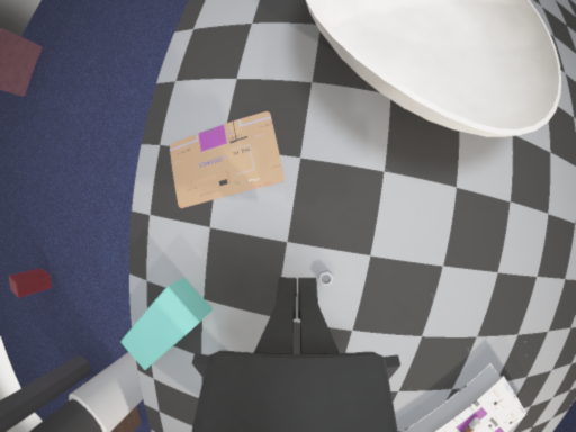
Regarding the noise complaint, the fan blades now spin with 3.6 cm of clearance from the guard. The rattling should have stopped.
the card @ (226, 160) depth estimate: 17.5 cm
